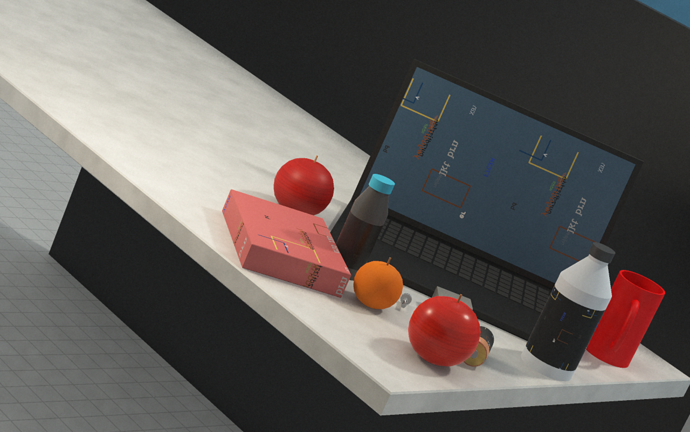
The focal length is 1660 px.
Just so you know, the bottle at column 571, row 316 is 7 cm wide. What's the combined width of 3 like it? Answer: That would be 21 cm.
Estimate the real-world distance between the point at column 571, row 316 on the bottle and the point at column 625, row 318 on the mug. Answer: Straight line: 18 cm.
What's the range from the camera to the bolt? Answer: 214 cm.
